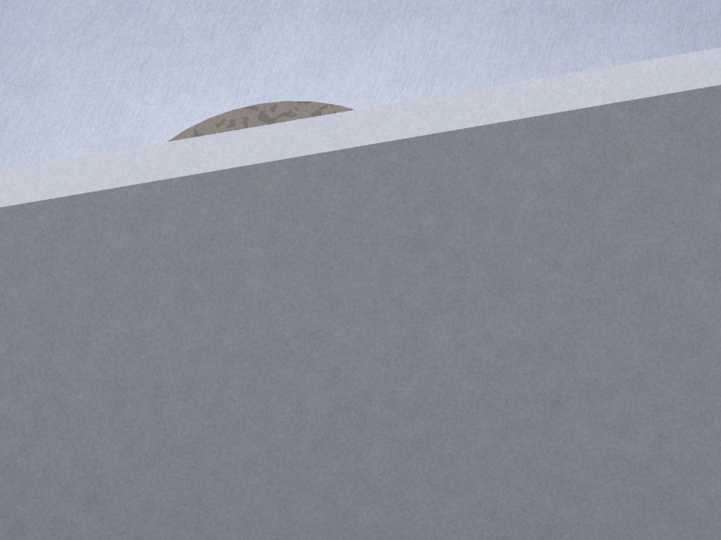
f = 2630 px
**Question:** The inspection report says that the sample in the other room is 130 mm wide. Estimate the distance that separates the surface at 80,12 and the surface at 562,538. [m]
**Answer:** 1.705 m.

